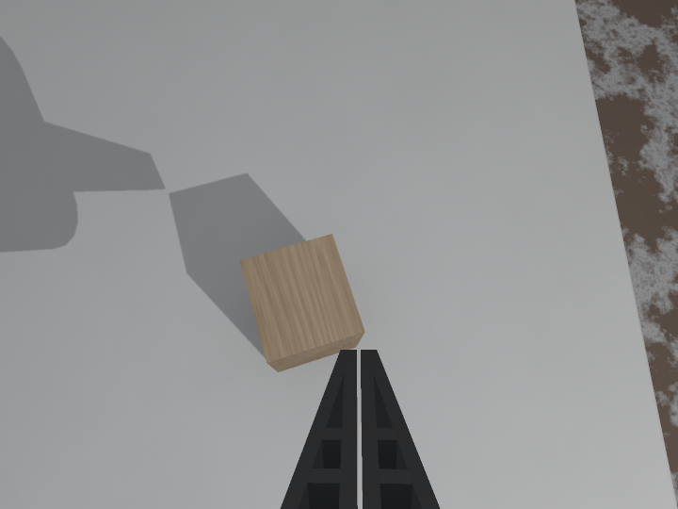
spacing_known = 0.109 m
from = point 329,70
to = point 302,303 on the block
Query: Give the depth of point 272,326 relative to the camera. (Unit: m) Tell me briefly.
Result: The distance from the camera to point 272,326 is 0.123 m.
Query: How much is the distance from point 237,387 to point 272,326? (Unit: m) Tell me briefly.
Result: Point 237,387 and point 272,326 are 0.039 m apart.
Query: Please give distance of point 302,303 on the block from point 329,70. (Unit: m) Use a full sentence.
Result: As the crow flies, point 302,303 on the block to point 329,70 is 0.109 m.
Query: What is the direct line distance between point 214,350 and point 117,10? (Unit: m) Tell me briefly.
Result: Going straight from point 214,350 to point 117,10 covers 0.148 m.
